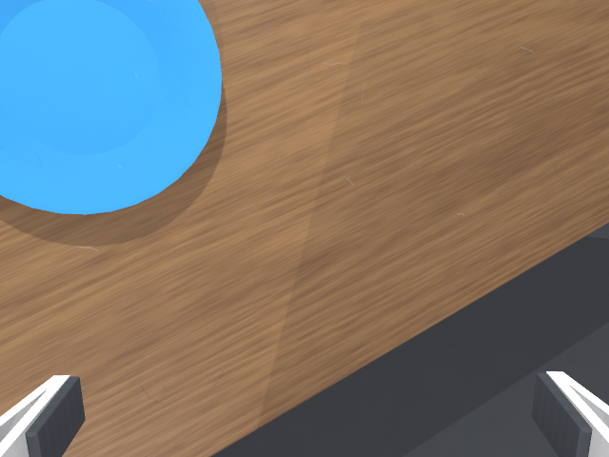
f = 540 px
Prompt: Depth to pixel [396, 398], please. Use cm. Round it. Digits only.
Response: 79

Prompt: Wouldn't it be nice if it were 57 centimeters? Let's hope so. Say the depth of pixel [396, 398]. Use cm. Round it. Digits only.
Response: 79

